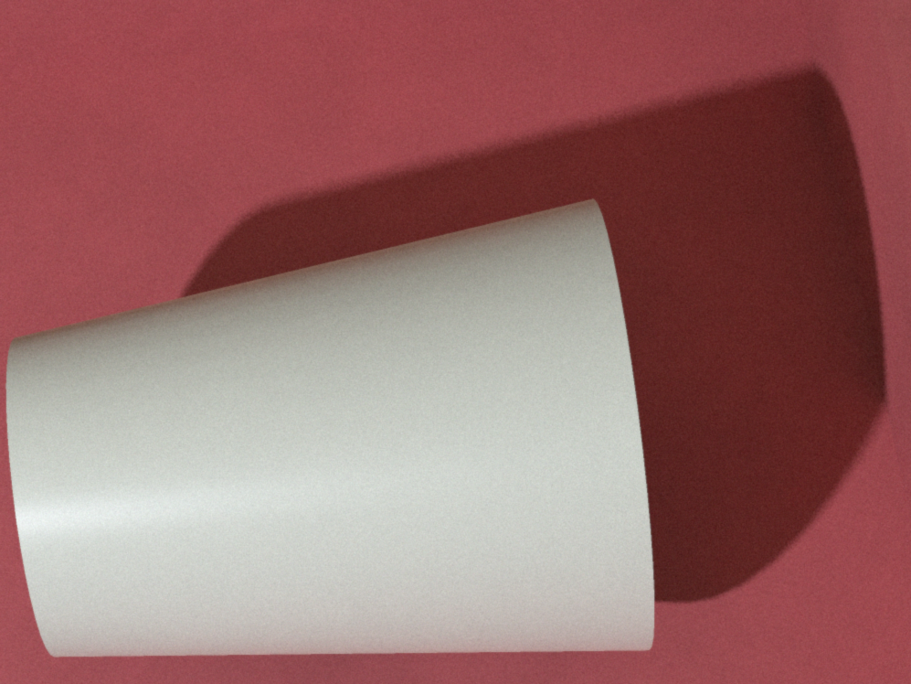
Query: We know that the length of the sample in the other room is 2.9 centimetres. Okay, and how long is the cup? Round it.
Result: approximately 11 centimetres
